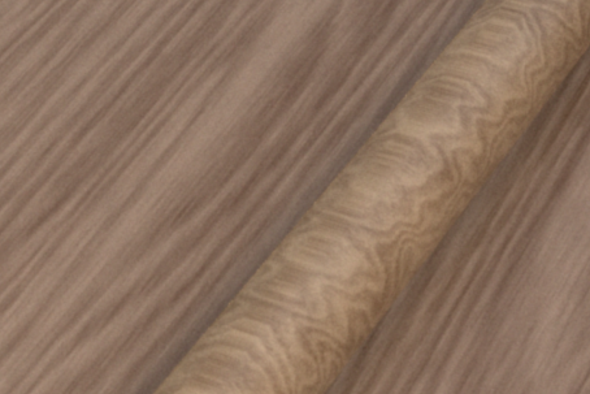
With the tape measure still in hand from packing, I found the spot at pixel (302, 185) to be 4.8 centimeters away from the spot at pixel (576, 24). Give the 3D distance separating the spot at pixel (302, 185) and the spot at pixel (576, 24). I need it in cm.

4.8 centimeters

